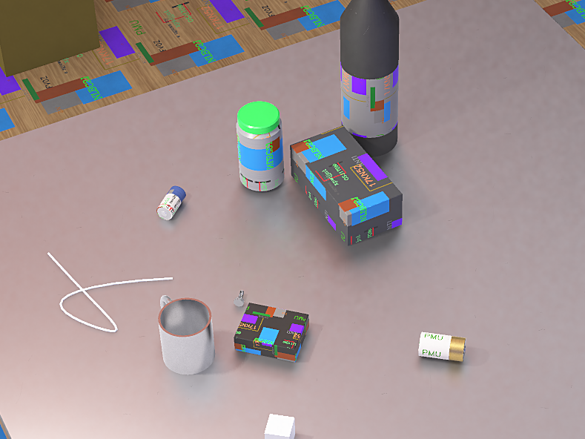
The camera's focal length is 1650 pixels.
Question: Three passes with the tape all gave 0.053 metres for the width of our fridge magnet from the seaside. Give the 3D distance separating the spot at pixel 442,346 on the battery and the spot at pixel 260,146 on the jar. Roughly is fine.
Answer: 0.4 metres.

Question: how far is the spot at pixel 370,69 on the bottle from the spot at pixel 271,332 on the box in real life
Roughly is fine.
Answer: 0.4 metres.

